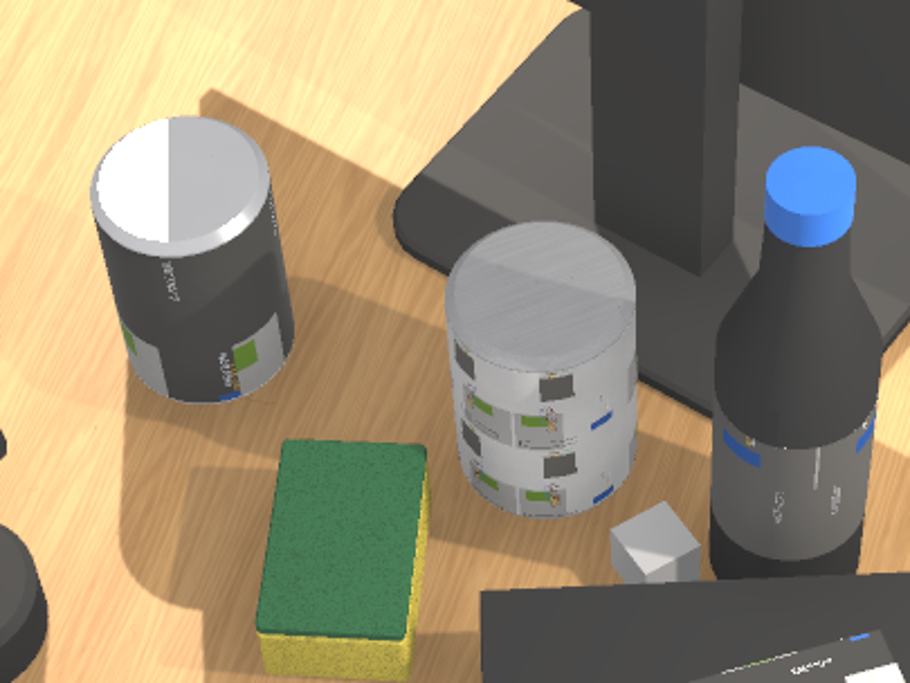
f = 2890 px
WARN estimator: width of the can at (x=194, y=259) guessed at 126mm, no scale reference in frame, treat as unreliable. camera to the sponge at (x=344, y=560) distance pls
1147mm
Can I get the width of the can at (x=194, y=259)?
71mm
